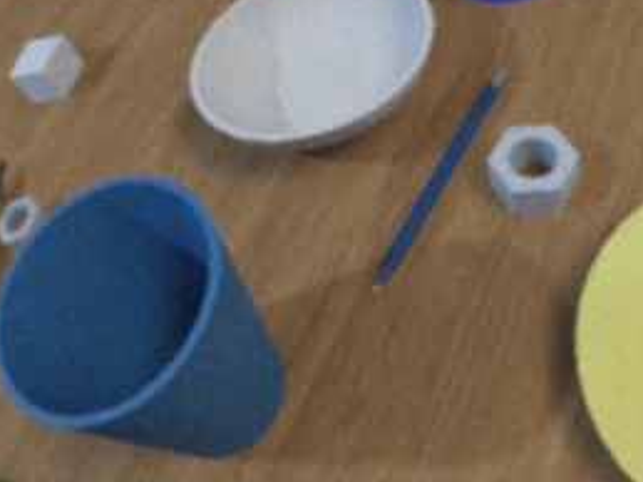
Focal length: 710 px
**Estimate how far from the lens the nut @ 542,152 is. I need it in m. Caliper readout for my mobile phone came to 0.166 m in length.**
0.284 m

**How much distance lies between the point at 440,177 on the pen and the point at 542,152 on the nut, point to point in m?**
0.044 m

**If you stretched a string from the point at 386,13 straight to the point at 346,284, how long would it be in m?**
0.143 m

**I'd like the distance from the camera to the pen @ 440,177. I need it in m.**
0.292 m

